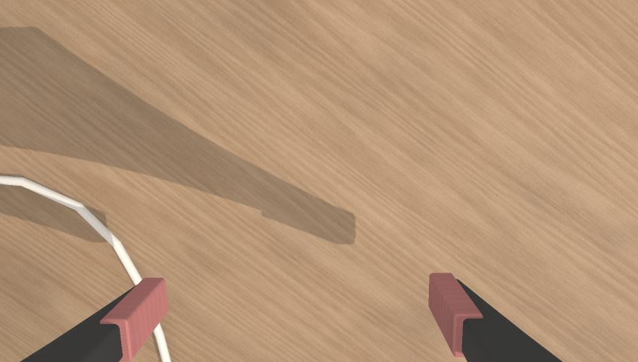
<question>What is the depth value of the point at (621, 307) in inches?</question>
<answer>6.3</answer>
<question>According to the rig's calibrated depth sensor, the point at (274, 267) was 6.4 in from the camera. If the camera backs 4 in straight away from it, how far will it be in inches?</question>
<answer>10.4</answer>
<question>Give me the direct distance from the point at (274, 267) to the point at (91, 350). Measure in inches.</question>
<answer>3</answer>
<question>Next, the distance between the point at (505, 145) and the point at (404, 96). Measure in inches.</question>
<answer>1.6</answer>
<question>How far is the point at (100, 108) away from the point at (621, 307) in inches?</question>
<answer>8.2</answer>
